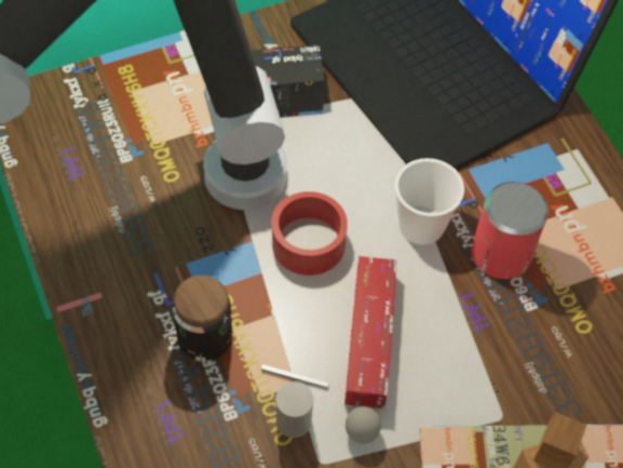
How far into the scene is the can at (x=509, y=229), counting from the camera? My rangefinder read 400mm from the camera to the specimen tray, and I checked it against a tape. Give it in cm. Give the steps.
Real span: about 12.4 cm
Opposite edges: (491, 276), (525, 184)
Span in the image = sqrt((525 - 491)^2 + (276 - 184)^2) = 98 px
Focal length: about 1170 px
Distance from the camera = focal length * real span / span in the image = 1170 * 12.4 / 98 = 148.0 cm
